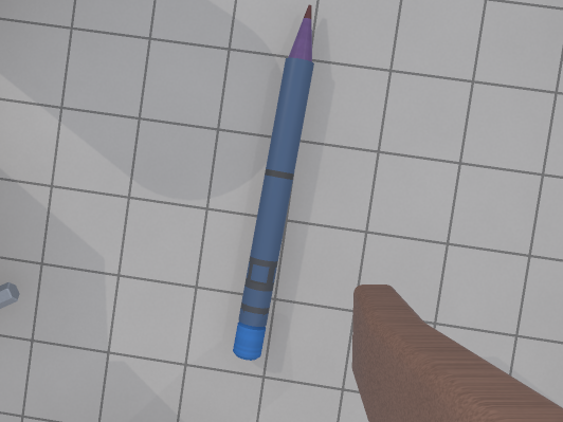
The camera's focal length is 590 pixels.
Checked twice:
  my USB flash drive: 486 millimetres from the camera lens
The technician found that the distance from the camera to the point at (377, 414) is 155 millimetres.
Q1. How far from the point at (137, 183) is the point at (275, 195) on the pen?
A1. 57 millimetres

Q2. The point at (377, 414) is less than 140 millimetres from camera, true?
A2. No

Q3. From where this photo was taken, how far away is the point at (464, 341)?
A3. 234 millimetres

